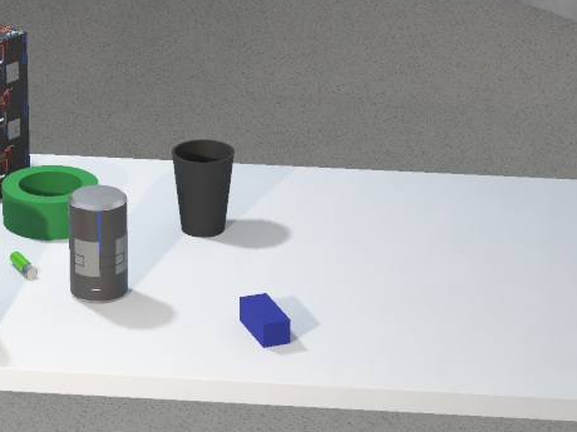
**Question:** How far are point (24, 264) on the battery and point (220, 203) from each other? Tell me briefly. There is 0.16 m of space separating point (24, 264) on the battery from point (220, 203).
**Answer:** The Euclidean distance from point (24, 264) on the battery to point (220, 203) measures 0.16 m.

